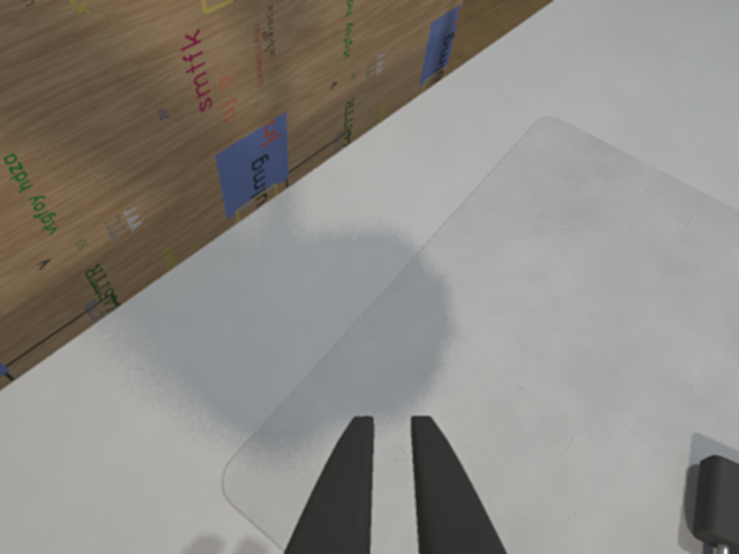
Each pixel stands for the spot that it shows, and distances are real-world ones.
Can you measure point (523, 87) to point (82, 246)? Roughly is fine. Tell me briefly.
About 43 cm, straight-line.
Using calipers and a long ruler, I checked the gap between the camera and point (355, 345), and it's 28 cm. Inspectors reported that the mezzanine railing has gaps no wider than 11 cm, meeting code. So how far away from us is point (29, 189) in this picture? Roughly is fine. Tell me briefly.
47 cm from the camera.
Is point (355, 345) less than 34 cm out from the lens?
yes
